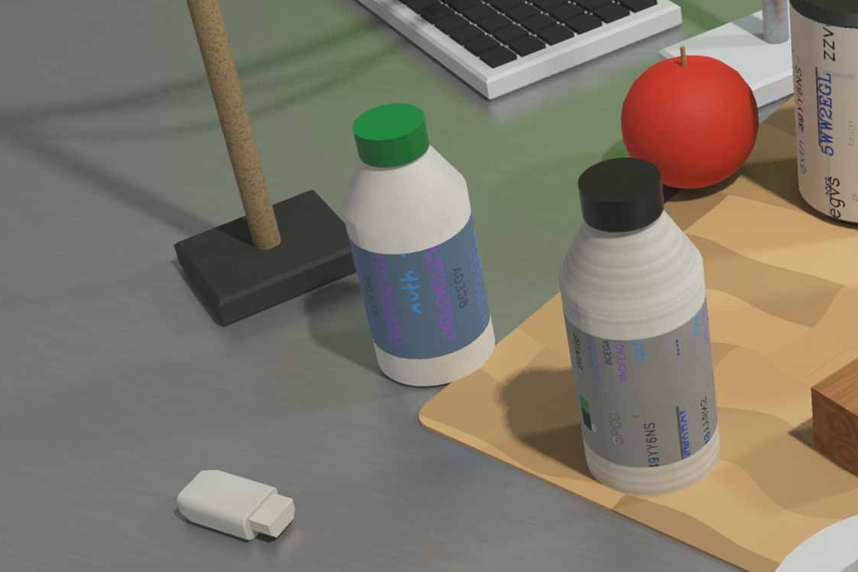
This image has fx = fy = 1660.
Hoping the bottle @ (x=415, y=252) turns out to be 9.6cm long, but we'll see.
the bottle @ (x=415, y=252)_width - 5.3cm
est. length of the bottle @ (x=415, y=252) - 12.5cm
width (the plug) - 2.4cm
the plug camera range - 66.3cm
